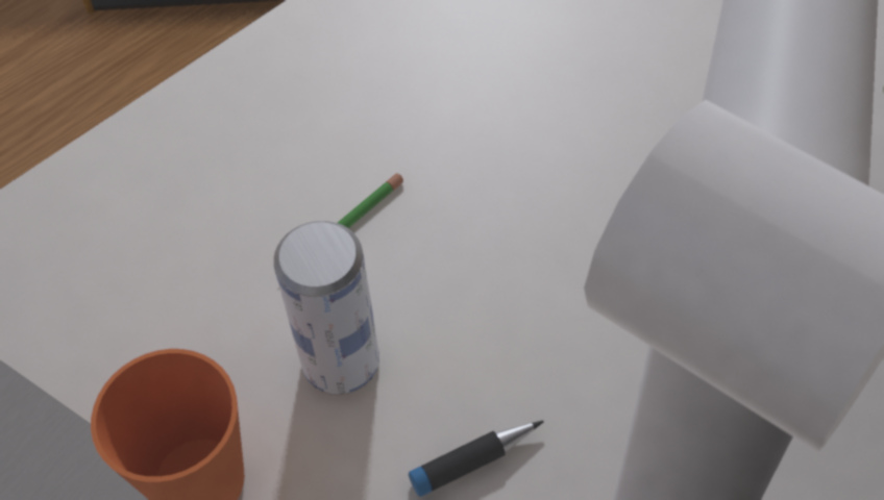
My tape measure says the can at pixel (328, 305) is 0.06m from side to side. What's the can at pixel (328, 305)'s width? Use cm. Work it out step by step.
Actual span ≈ 6.0 cm, as given
Answer: 6.0 cm
